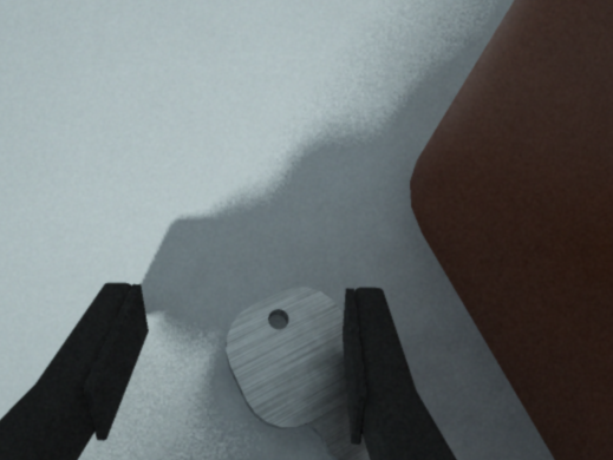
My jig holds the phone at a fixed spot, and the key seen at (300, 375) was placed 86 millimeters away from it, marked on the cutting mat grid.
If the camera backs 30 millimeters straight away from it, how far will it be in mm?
116 millimeters
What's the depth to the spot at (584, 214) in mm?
About 67 millimeters
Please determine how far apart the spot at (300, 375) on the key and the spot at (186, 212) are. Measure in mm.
About 37 millimeters
